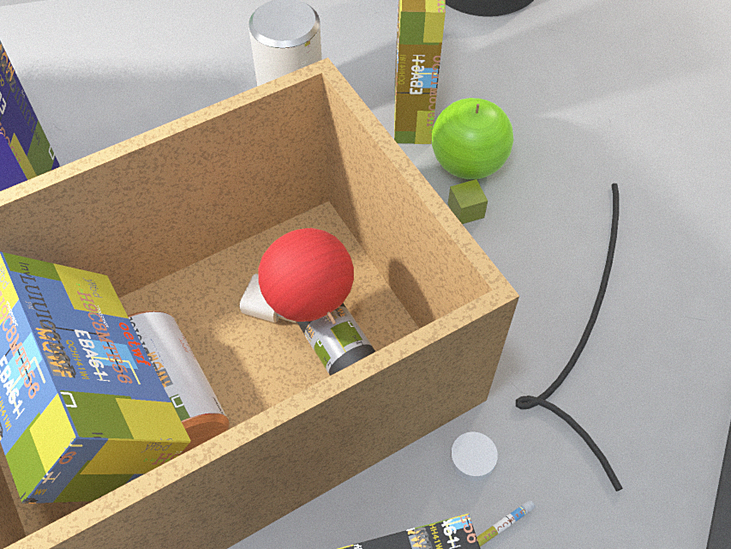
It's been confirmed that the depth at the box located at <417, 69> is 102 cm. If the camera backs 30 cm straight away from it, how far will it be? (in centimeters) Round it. 132 cm
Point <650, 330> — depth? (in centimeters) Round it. 98 cm
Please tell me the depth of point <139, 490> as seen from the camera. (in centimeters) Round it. 64 cm
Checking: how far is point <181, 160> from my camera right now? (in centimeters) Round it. 88 cm
